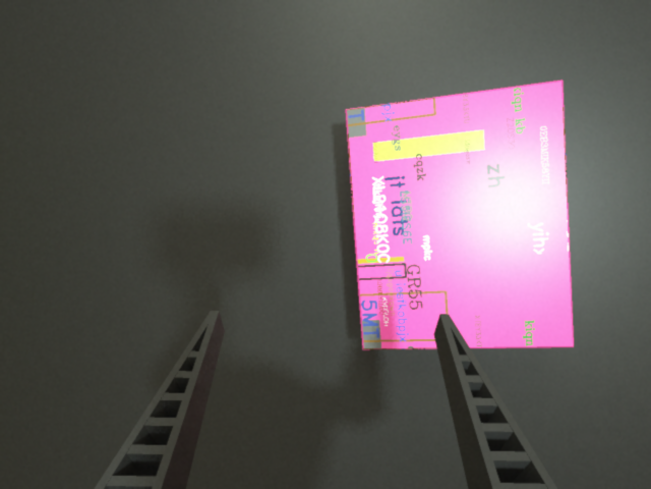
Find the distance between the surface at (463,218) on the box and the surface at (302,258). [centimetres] Approximately 8.9 cm.
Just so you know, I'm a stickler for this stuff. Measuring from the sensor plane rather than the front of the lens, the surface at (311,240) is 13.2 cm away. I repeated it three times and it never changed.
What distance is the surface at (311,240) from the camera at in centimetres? 13.2 cm.
